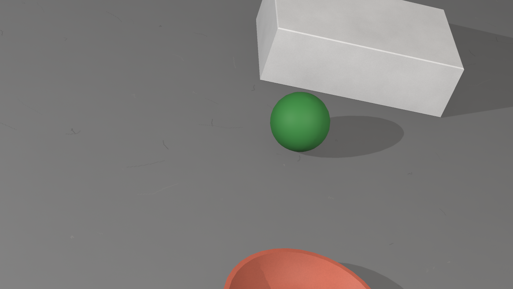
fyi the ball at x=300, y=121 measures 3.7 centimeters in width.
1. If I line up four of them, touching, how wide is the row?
14.8 centimeters
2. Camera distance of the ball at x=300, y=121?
Around 61.7 centimeters
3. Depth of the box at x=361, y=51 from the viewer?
Around 68.2 centimeters
